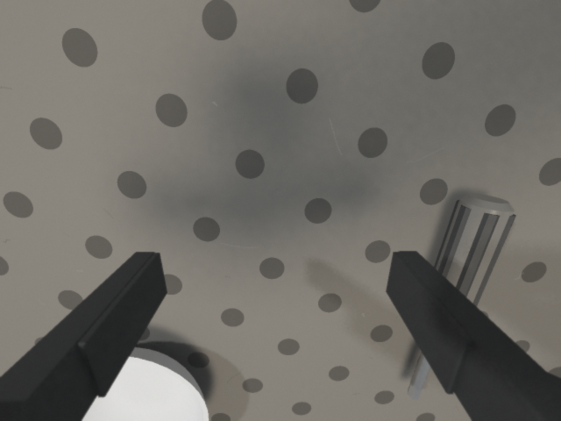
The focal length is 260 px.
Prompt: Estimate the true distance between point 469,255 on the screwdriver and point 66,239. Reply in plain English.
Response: Straight line: 217 mm.

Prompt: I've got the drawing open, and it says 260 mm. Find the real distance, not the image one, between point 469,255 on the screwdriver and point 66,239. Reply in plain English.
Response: It's 260 mm, as stated.

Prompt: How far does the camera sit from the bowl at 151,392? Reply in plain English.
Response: The camera is 222 mm from the bowl at 151,392.

